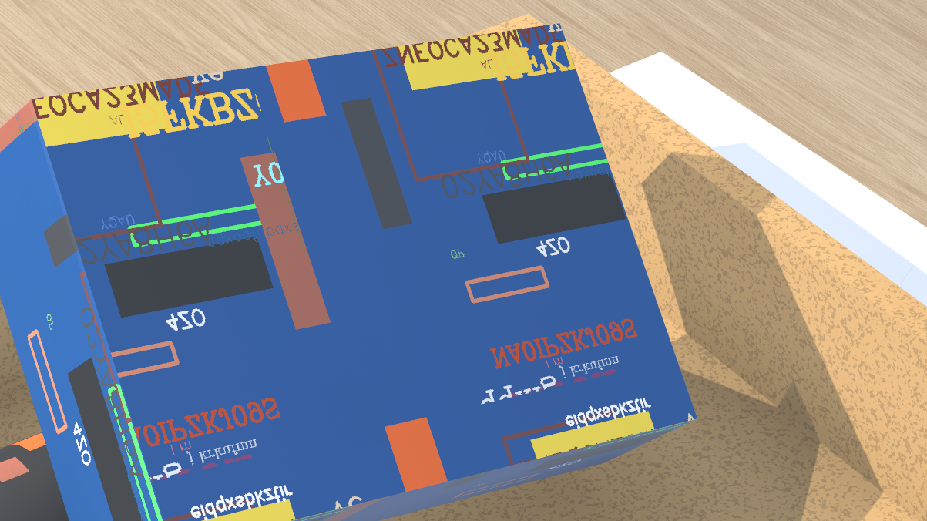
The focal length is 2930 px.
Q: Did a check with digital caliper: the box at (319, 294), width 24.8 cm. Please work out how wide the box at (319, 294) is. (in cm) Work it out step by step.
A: Real size = 24.8 cm (from the question)
No estimate is needed, so the answer is 24.8 cm.
